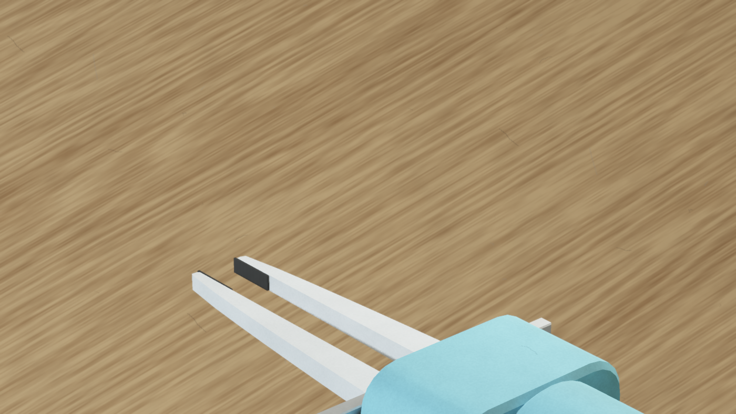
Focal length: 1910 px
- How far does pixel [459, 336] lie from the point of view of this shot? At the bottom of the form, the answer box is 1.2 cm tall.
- 65.2 cm
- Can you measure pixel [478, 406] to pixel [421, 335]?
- 8.9 cm
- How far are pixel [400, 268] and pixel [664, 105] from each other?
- 31.9 cm
